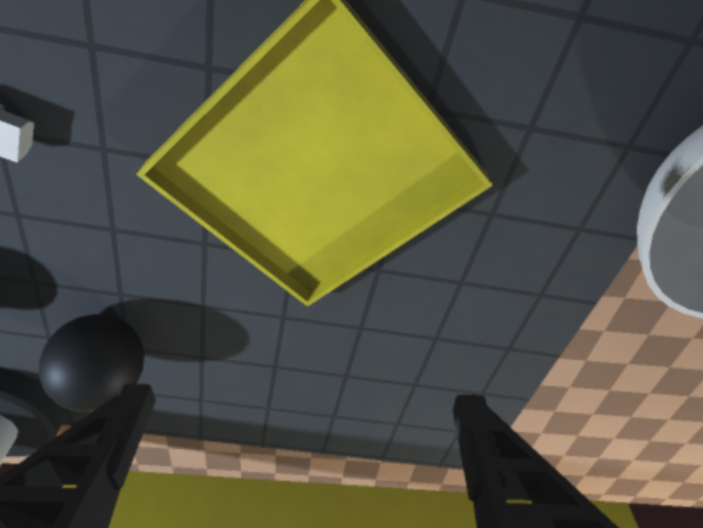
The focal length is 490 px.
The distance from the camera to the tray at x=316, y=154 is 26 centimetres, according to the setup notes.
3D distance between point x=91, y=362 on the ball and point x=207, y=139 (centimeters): 15.8
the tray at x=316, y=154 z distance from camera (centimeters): 26
